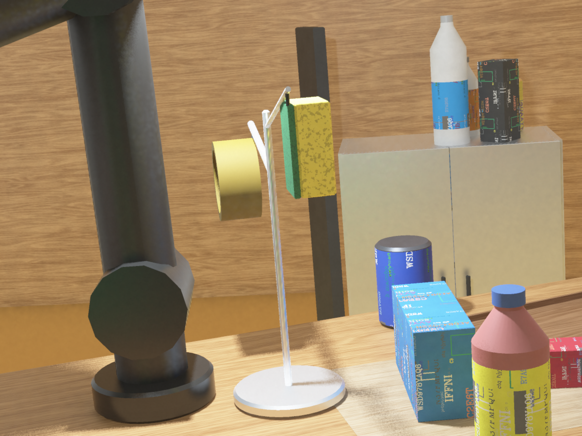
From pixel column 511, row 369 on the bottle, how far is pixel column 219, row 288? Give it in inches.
about 122.2 inches
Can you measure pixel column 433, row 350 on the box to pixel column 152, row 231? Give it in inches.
about 12.5 inches
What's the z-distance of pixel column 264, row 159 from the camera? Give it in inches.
about 42.9 inches
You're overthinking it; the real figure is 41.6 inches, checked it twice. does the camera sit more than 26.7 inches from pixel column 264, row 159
yes
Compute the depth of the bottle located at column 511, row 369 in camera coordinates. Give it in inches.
about 34.1 inches
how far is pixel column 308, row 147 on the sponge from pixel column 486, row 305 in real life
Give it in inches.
about 21.8 inches
